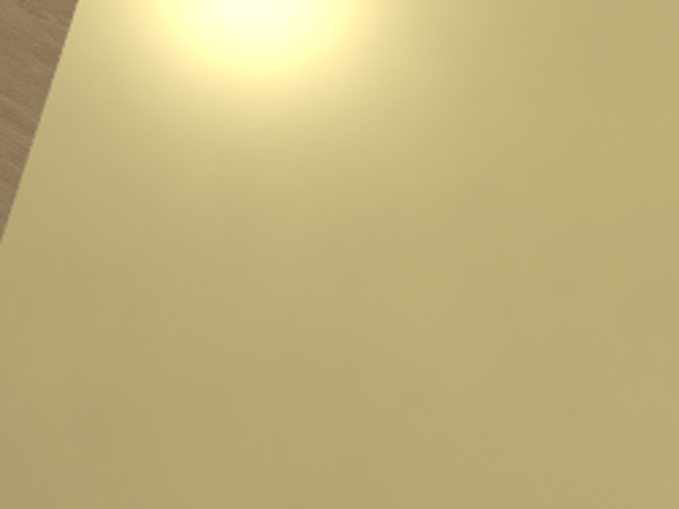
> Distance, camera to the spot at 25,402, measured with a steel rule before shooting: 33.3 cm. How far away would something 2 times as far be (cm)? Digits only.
66.6
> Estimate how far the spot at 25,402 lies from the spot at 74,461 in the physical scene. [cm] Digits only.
2.4
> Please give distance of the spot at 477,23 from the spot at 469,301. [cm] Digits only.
7.2
